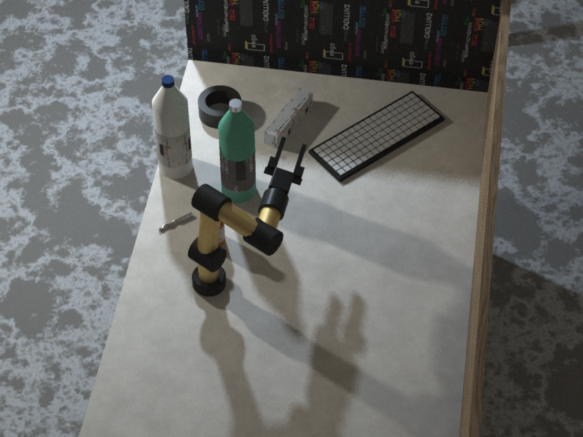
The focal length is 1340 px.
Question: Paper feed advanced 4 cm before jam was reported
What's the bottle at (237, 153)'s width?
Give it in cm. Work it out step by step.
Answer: Depth ≈ 325.8 cm
Edges: (219, 151), (254, 149)
Apparent size = √((254 - 219)² + (151 - 149)²) = 35 px
Real size = depth × apparent size / focal length = 325.8 × 35 / 1340 = 8.5 cm
